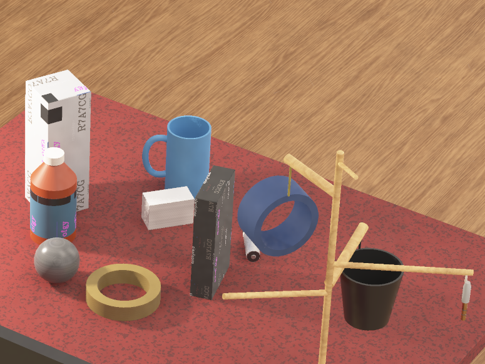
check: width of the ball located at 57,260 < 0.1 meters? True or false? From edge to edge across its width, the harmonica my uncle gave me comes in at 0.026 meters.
true

